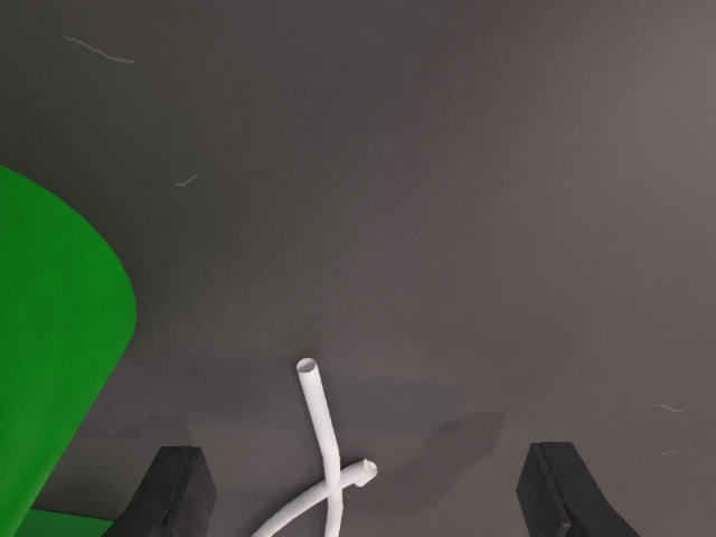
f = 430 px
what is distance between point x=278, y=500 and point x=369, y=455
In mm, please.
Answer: 48 mm
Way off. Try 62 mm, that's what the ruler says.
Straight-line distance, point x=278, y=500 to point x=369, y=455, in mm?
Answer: 62 mm
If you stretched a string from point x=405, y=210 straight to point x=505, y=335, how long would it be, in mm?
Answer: 63 mm
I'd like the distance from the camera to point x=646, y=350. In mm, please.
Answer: 159 mm
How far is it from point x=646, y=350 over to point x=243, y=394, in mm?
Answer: 155 mm
